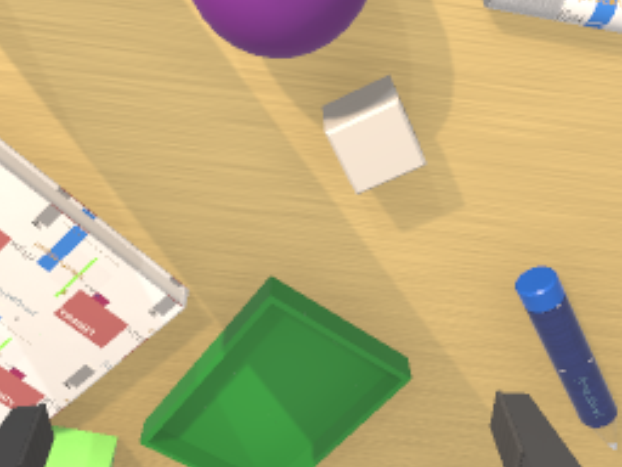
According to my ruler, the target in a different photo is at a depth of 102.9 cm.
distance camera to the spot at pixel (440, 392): 33.7 cm.
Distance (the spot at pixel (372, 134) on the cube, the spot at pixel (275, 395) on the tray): 14.7 cm.
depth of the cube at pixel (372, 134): 24 cm.
